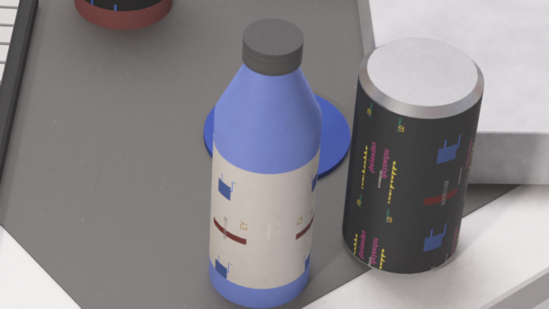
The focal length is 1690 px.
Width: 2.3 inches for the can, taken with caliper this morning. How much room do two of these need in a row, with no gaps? 4.6 inches
